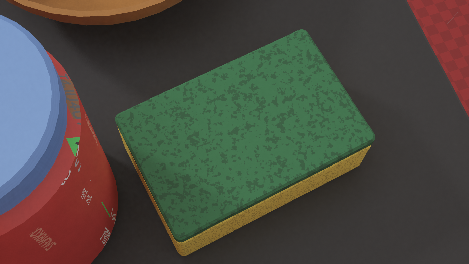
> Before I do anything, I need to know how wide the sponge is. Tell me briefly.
Around 6.8 cm across.
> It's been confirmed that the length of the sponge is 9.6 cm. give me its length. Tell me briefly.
9.6 cm end to end.
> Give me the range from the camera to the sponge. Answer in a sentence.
It's 28.2 cm away.
